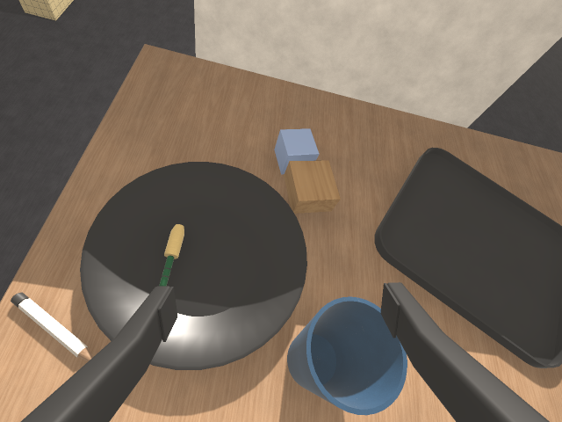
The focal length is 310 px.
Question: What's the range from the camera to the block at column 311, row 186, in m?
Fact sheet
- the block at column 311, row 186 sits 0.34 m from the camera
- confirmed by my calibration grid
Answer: 0.34 m

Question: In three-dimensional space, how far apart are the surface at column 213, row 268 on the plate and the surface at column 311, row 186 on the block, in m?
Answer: 0.135 m

